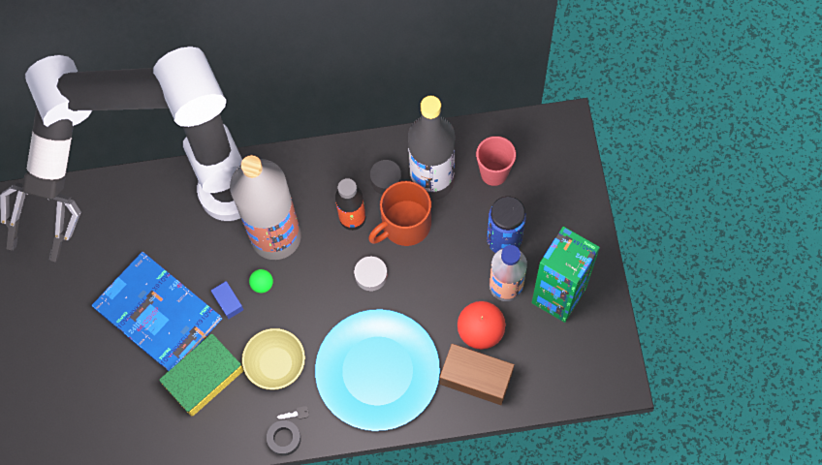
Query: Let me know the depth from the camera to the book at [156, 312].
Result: 222 centimeters
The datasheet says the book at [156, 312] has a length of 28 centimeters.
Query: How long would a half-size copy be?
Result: 14 centimeters
